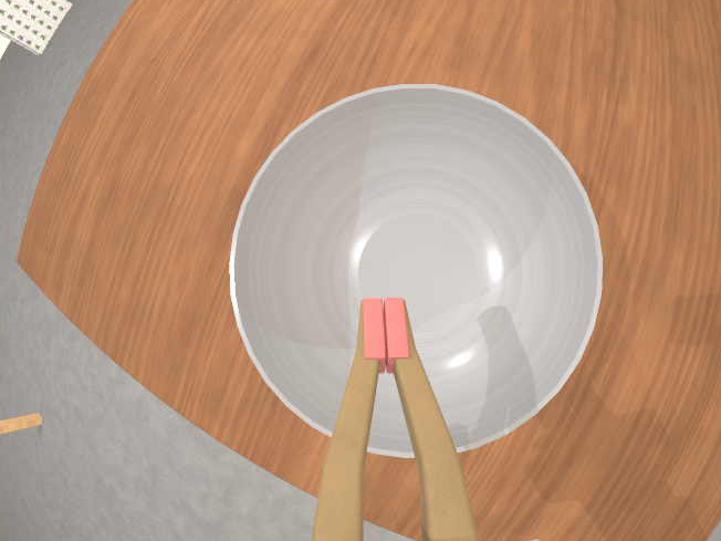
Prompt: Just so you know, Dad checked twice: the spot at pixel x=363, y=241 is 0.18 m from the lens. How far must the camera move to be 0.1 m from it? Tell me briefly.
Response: Going by the figure you gave, it's 0.08 m.

